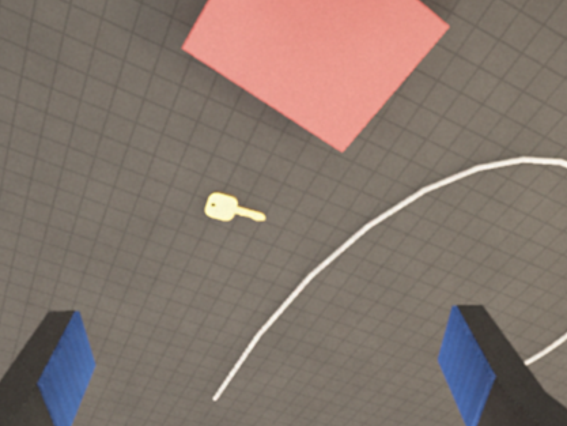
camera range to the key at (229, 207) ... 309 mm
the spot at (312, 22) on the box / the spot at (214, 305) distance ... 245 mm
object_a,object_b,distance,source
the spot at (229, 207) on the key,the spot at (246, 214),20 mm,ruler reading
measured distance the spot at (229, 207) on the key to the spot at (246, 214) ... 20 mm
